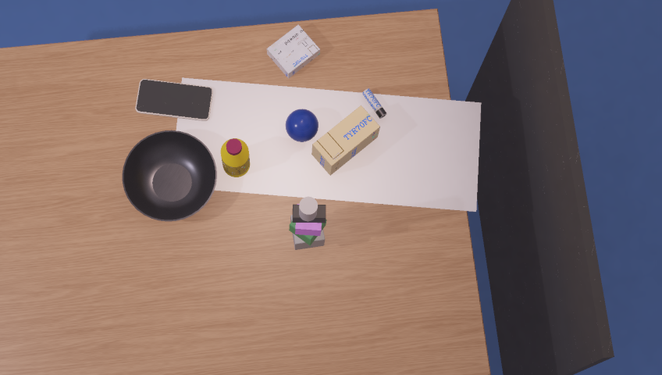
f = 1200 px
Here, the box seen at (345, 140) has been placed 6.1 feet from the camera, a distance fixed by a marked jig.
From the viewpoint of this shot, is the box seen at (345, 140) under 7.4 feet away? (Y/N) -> Y
